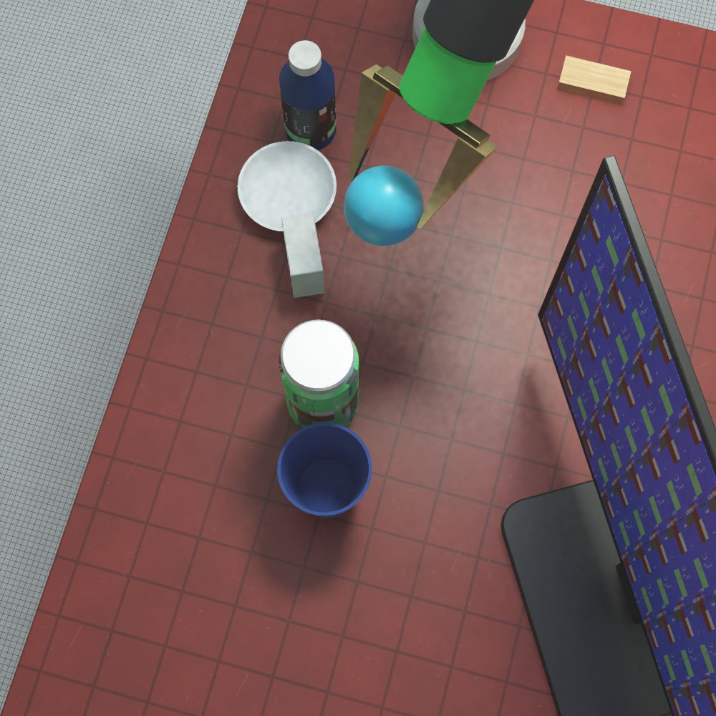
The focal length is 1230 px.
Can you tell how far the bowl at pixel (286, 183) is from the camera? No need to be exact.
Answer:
approx. 126 centimeters
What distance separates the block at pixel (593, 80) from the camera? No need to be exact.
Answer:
approx. 128 centimeters
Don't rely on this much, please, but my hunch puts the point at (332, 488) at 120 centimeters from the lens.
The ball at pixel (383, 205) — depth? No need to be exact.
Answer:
approx. 100 centimeters
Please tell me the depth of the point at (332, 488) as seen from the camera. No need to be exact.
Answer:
approx. 116 centimeters
